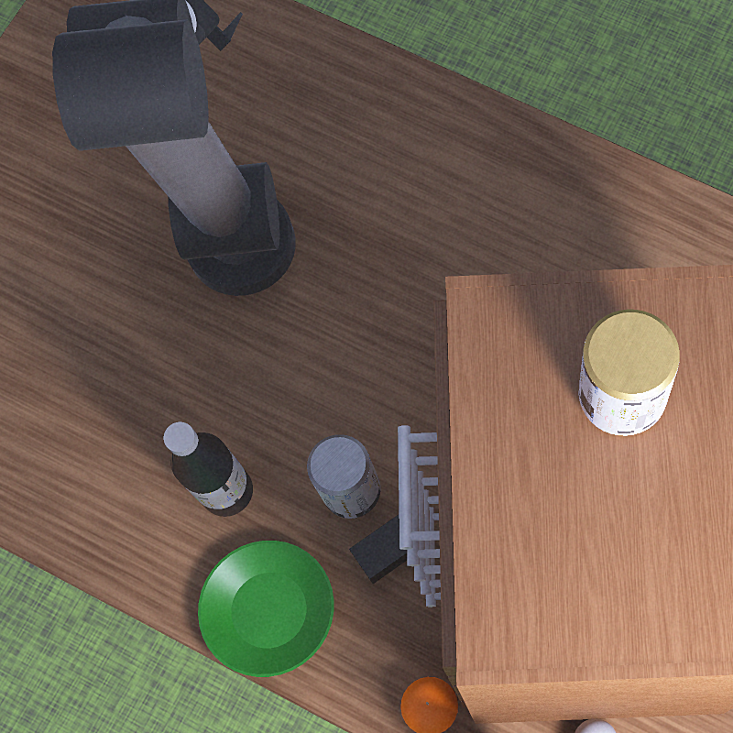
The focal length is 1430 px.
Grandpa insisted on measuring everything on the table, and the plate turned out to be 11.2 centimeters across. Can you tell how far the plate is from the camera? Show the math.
True size = 11.2 cm, as given
Edge pixels: (198, 608), (333, 608)
Size in the image = 333 − 198 = 135 px
Distance = focal length × true size / size in the image = 1430 × 11.2 / 135 = 118.6 cm
